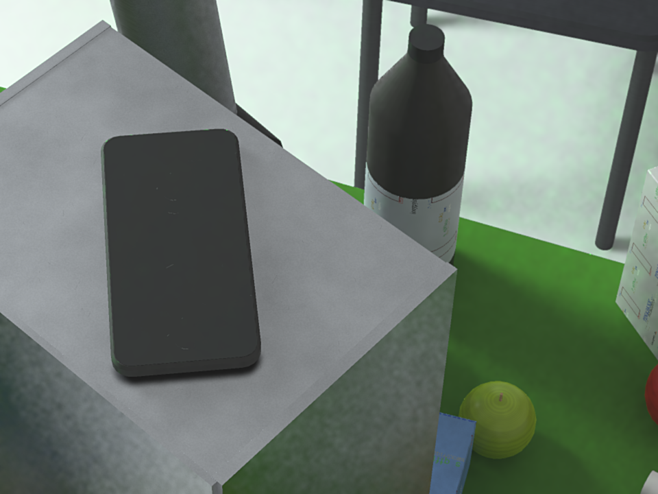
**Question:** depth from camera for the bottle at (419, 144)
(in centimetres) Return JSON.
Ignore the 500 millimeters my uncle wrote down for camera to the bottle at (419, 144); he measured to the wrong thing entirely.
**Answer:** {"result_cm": 153.5}

